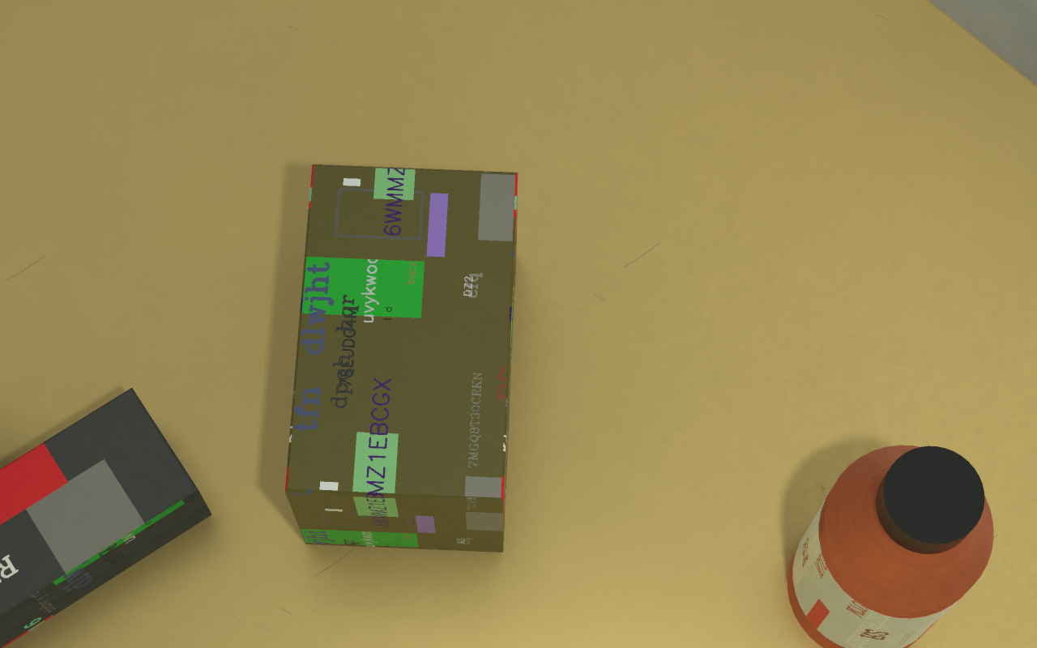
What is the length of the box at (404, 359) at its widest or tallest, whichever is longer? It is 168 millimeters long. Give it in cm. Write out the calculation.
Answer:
True span ≈ 16.8 cm (as stated)
So the length is 16.8 cm.
